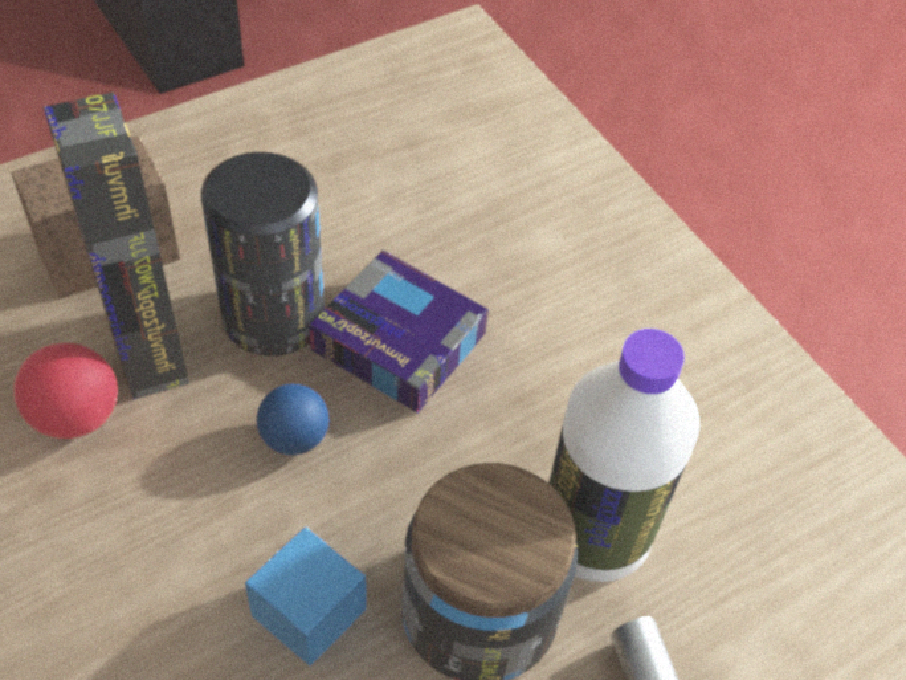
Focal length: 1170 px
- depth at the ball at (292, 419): 683 millimeters.
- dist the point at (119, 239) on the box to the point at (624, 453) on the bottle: 286 millimeters.
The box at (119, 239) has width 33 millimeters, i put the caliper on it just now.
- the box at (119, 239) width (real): 33 millimeters.
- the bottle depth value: 541 millimeters.
